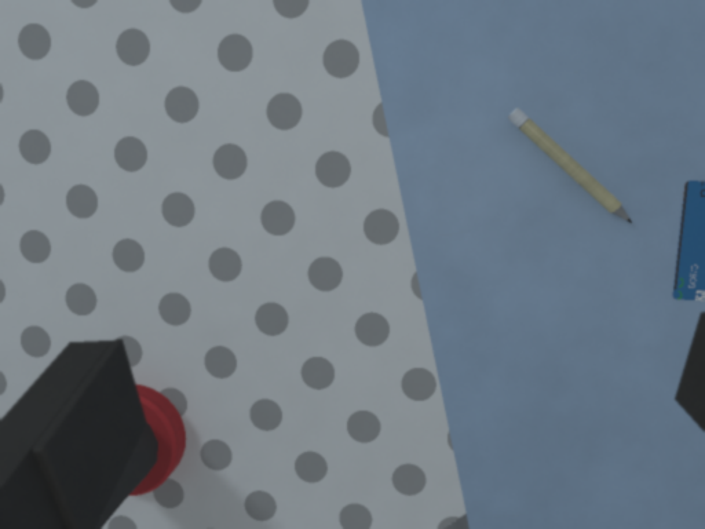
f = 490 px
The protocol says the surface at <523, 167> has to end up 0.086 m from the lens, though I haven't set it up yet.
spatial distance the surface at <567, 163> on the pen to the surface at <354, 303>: 0.186 m
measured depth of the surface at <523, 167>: 0.357 m
